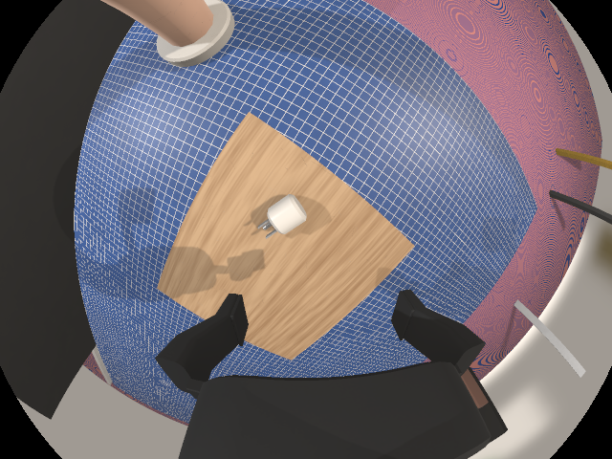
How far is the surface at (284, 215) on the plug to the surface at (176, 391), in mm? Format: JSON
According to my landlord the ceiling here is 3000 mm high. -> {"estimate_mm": 611}
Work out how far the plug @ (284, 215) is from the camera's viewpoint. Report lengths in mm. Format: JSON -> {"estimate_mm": 185}
